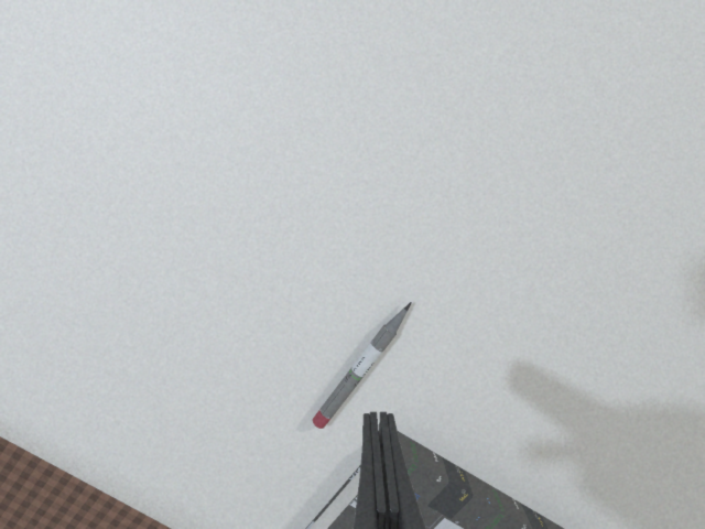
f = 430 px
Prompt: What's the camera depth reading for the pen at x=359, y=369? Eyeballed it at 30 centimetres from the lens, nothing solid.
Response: 26.5 centimetres.

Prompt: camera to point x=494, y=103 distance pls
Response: 22.8 centimetres.

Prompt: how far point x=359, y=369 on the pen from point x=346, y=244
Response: 7.9 centimetres.

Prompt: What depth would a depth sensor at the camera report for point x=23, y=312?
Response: 26.1 centimetres.

